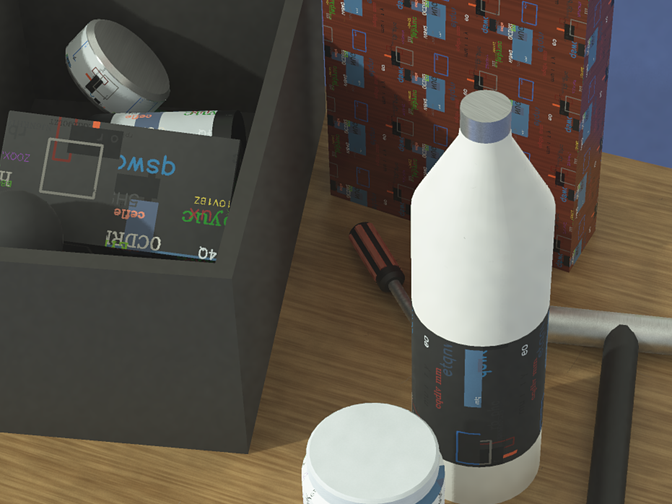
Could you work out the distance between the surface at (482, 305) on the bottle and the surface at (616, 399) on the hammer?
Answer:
around 20.6 centimetres
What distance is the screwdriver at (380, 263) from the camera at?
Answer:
around 147 centimetres
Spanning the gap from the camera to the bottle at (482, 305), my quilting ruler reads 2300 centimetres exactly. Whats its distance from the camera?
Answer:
I think there's been a mix-up: it looks like 119.6 centimetres, not 2300 centimetres.
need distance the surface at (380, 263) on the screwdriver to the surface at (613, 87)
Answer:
around 158.6 centimetres
